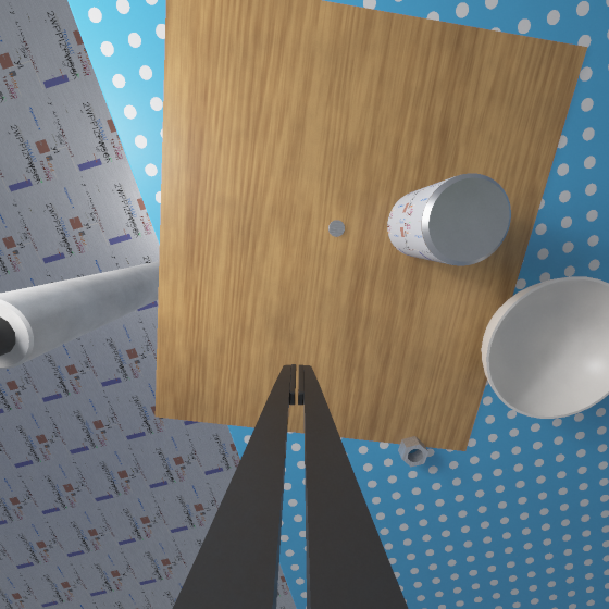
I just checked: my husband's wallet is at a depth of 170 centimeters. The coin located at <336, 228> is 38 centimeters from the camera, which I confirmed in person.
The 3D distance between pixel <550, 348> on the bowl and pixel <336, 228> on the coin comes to 34 centimeters.
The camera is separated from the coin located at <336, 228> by 38 centimeters.
